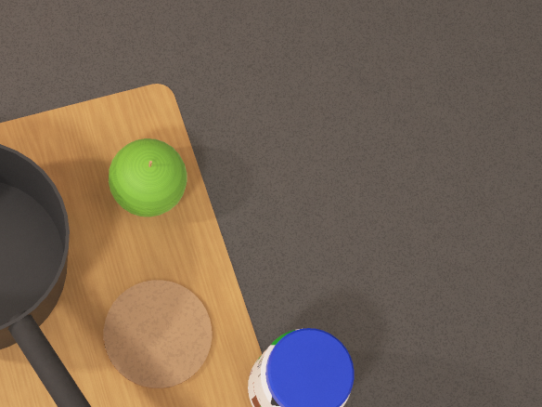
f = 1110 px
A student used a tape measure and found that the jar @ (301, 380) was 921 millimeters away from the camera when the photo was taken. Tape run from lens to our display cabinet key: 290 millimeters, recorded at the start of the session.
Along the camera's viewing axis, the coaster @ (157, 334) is 1009 millimeters out.
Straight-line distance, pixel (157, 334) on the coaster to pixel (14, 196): 185 millimeters.
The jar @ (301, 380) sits 921 millimeters from the camera.
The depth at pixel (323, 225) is 1072 millimeters.
